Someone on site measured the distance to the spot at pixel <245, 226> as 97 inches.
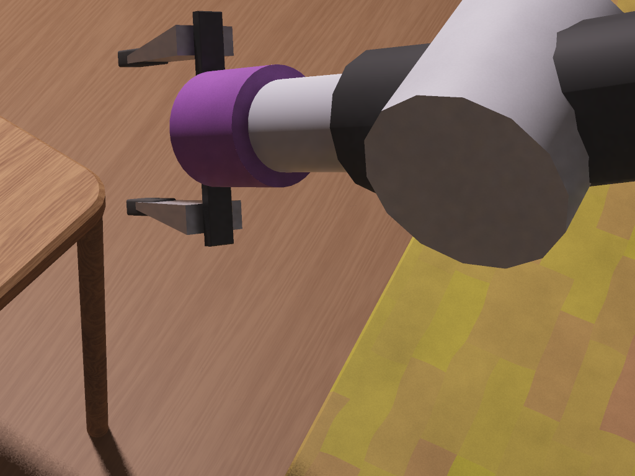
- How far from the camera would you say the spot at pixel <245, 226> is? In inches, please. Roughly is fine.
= 97
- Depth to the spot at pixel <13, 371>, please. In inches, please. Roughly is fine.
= 86
